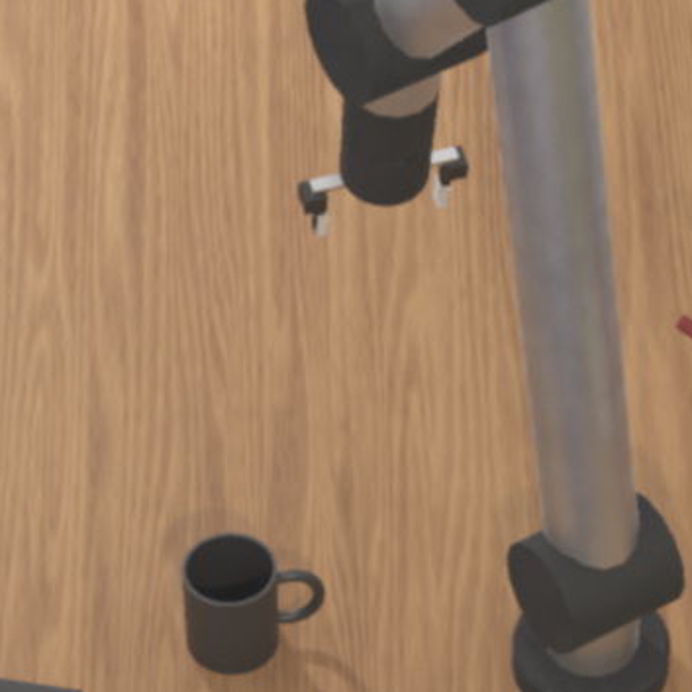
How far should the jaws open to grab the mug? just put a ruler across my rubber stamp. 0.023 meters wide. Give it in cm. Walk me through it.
Depth ~ 310.3 cm
Edge pixels: (188, 552), (280, 640)
Apparent size = sqrt((280 - 188)**2 + (640 - 552)**2) = 127 px
Focal length ~ 4010 px
Actual size = depth * apparent size / focal length = 310.3 * 127 / 4010 = 9.8 cm
